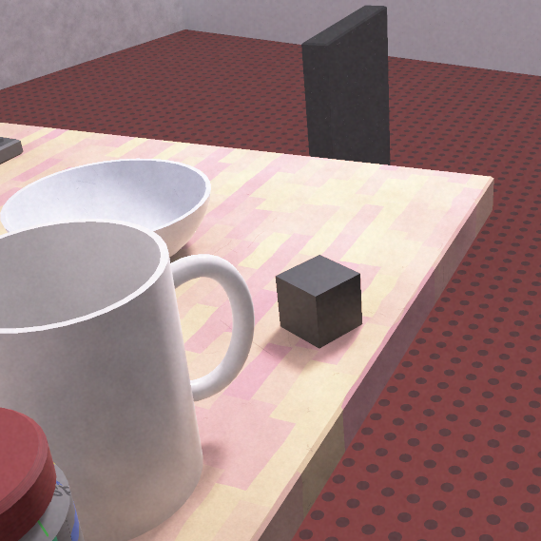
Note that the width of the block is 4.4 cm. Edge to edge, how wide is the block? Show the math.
True size ≈ 4.4 cm (your figure)
Answer: 4.4 cm
